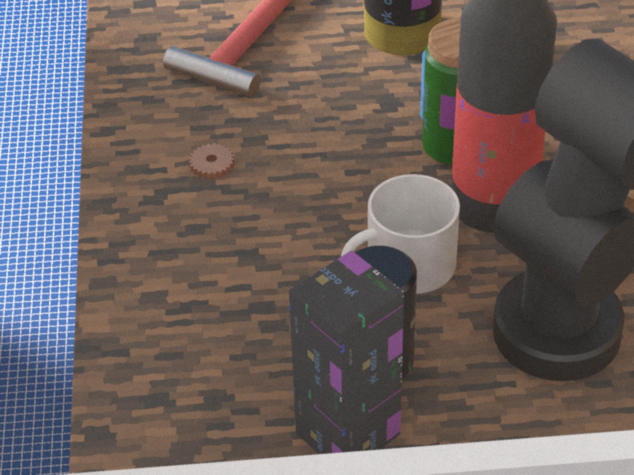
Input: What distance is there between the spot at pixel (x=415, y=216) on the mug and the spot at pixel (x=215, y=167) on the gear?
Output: about 0.22 m
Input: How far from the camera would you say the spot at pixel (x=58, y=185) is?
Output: about 2.72 m
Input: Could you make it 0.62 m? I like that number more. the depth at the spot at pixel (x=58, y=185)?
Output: about 2.72 m
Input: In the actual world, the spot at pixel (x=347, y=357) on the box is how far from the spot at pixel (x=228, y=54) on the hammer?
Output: about 0.59 m
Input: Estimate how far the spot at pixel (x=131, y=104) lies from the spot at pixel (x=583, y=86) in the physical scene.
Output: about 0.61 m
